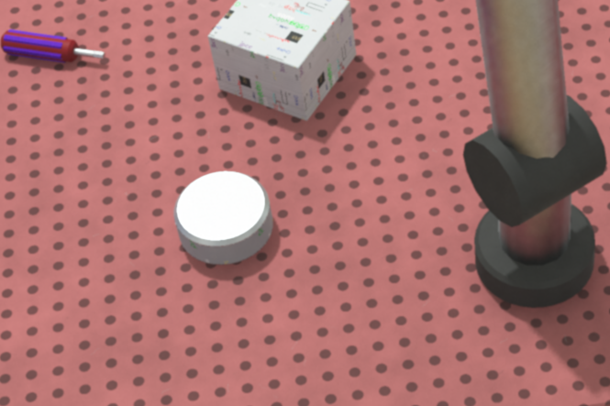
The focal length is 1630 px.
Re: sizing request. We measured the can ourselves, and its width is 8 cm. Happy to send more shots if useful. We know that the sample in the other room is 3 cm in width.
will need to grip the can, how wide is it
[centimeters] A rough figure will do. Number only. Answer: 8
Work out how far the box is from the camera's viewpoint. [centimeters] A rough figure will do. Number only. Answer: 143
